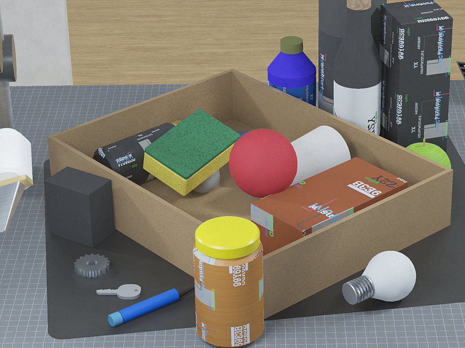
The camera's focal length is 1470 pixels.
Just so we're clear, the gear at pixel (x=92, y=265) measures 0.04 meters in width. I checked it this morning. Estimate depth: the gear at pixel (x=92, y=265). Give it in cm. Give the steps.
Actual size = 4.0 cm (given)
Opposite edges: (74, 266), (109, 264)
Size in the image = sqrt((109 - 74)**2 + (266 - 264)**2) = 35 px
Distance from the camera = focal length * actual size / size in the image = 1470 * 4.0 / 35 = 168.0 cm
